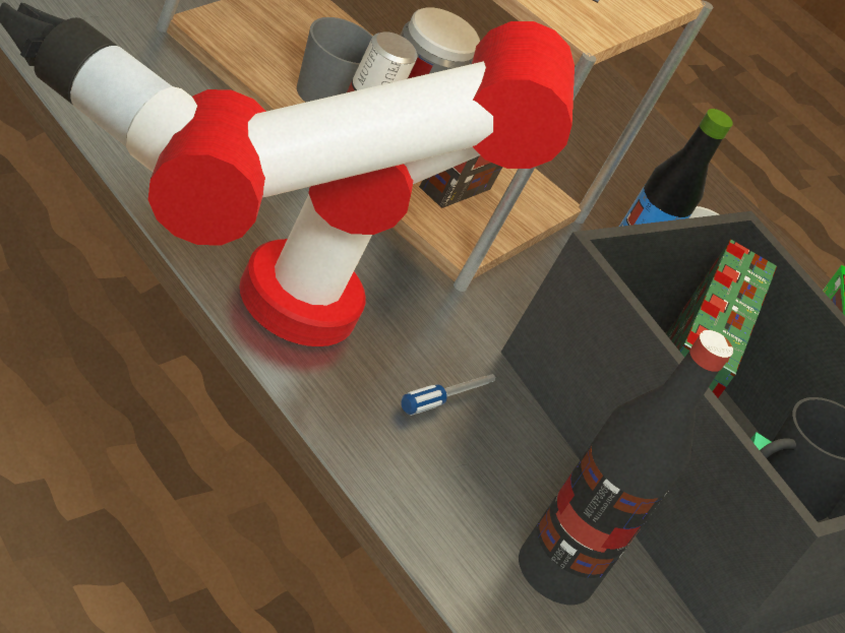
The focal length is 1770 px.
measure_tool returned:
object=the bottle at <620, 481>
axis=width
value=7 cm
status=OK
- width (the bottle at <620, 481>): 7 cm
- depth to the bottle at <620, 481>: 138 cm
